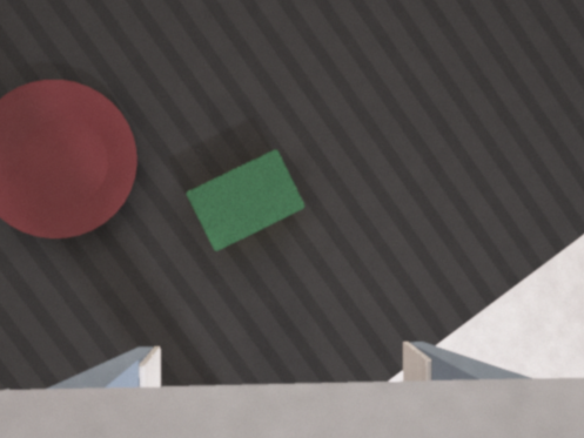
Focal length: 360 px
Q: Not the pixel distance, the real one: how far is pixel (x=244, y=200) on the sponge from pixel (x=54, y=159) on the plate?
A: about 22.8 centimeters
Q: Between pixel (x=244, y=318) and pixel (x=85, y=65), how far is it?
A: about 35.5 centimeters
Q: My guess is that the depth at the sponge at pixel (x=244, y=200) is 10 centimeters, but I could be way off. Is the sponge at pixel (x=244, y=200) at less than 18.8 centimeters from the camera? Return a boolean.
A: false
